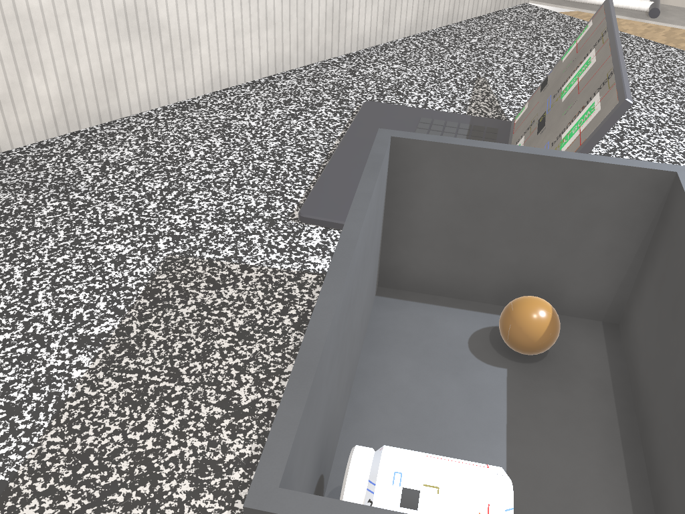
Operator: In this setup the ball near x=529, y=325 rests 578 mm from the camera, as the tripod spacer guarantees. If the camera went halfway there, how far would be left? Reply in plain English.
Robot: Going by the figure you gave, it's 289 mm.
